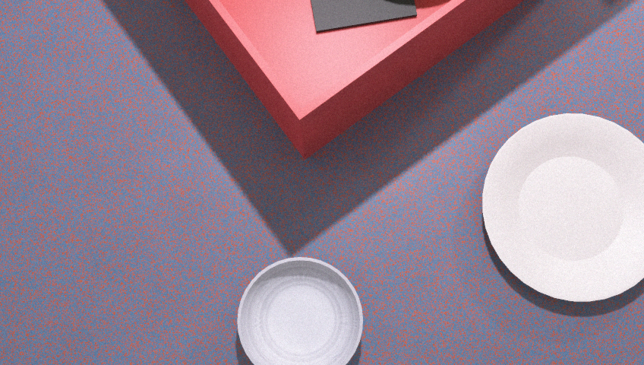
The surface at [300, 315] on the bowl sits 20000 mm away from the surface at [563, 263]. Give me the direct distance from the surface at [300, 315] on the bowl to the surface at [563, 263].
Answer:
Roughly 261 mm. The 20000 mm figure must have the wrong number or unit.
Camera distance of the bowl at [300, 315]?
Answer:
749 mm
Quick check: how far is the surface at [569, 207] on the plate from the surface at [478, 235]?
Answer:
94 mm
